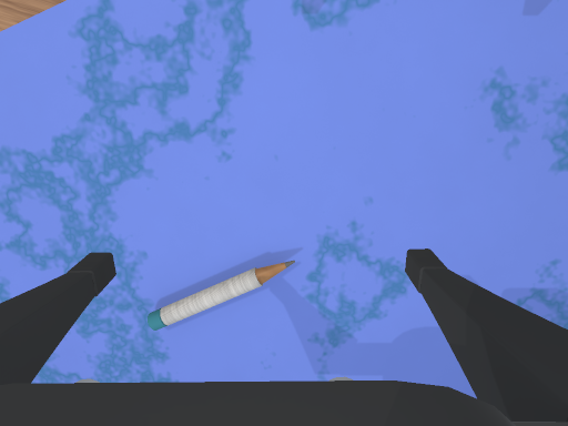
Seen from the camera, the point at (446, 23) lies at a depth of 200 mm.
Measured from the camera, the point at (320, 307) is 248 mm away.
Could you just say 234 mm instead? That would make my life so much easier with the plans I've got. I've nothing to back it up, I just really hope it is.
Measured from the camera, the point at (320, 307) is 248 mm away.
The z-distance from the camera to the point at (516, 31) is 200 mm.
